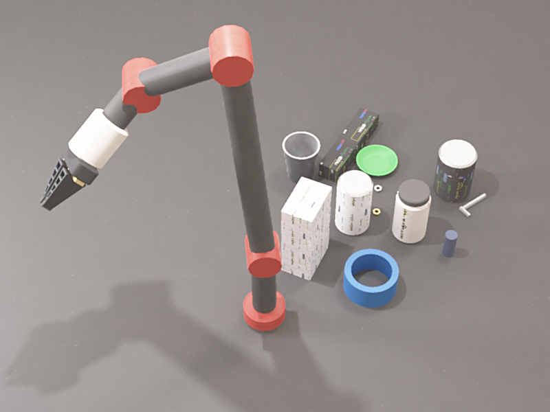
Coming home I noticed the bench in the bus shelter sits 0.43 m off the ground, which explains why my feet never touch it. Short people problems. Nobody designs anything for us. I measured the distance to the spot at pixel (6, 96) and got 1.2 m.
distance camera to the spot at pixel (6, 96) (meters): 1.2
